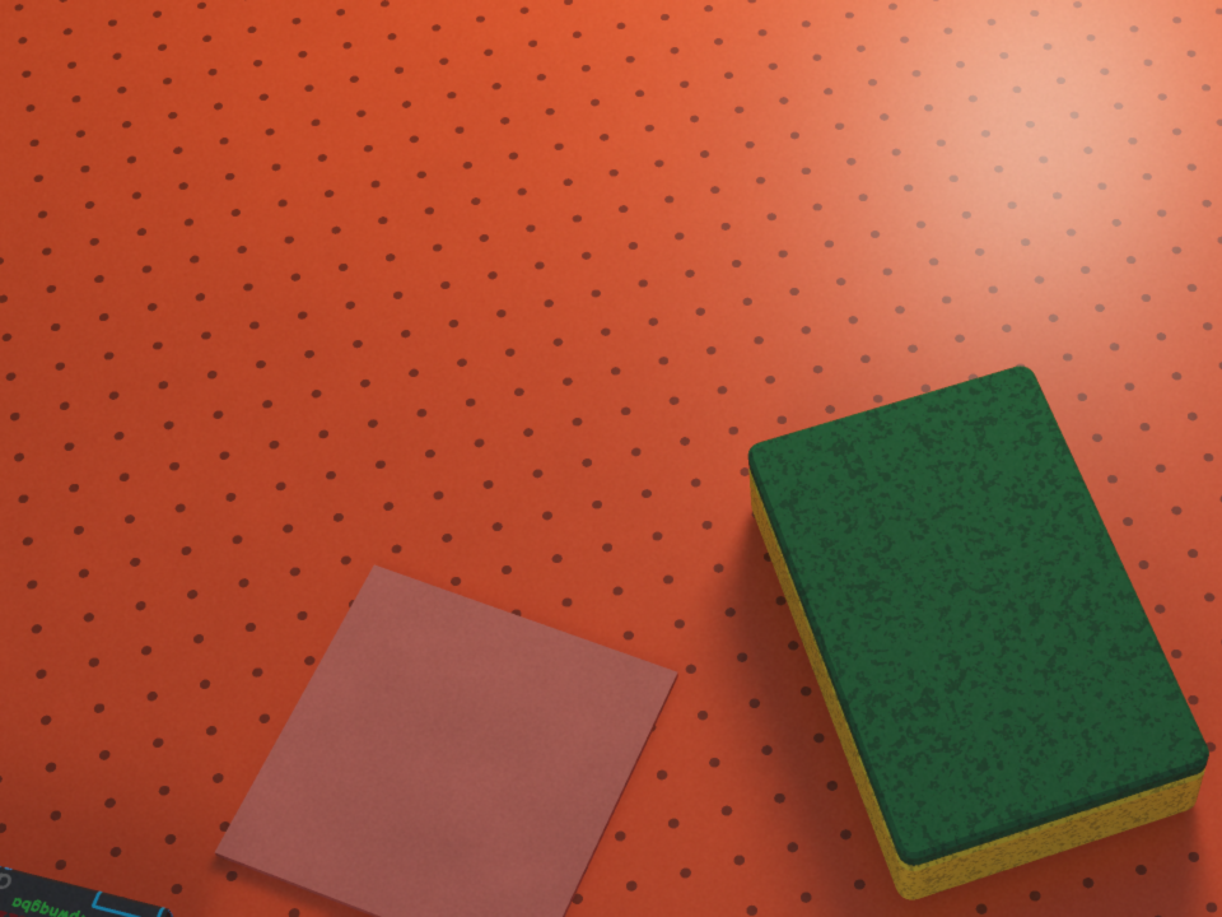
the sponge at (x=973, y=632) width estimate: 7.4 centimetres
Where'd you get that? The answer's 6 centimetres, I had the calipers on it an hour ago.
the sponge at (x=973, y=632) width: 6 centimetres
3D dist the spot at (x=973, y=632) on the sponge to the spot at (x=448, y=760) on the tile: 10 centimetres
